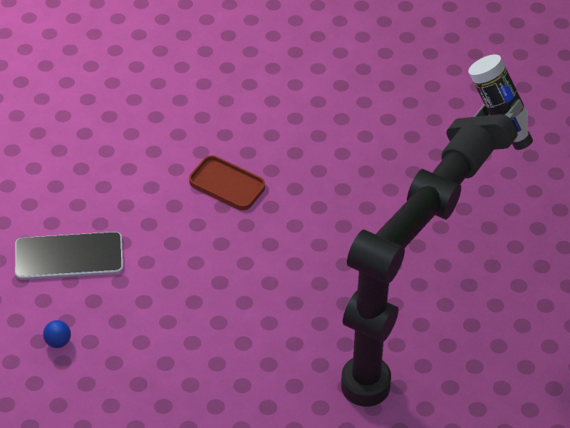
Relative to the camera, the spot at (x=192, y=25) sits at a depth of 3.2 m.
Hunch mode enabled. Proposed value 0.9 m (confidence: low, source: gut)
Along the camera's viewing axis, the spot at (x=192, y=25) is 3.2 m out.
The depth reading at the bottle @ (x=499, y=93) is 2.8 m.
